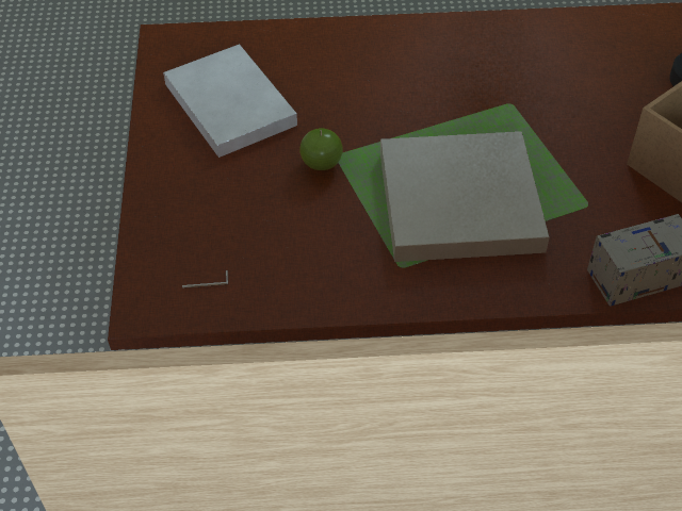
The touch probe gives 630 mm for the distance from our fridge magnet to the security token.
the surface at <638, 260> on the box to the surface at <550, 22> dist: 620 mm
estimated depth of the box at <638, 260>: 1435 mm
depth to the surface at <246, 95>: 1727 mm
